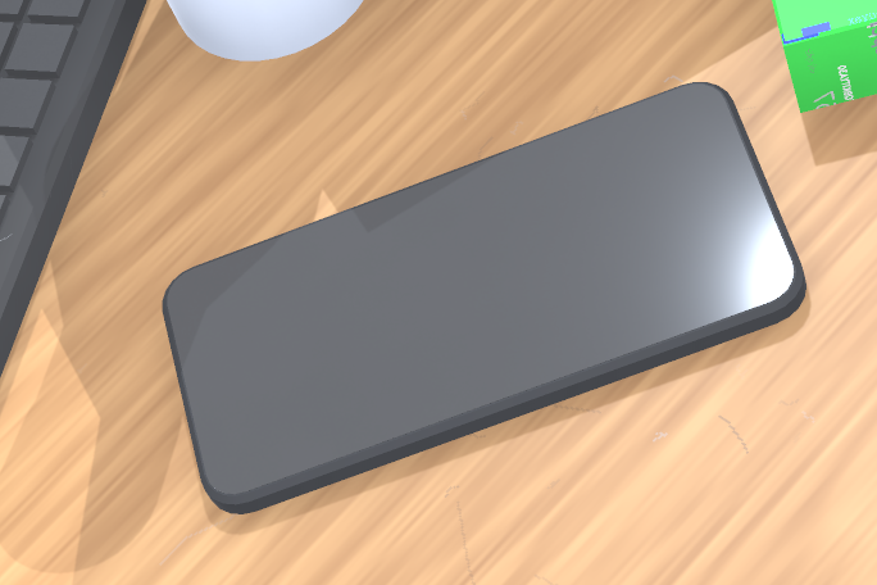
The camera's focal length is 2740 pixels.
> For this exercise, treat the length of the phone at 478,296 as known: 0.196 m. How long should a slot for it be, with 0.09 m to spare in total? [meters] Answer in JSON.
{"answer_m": 0.286}
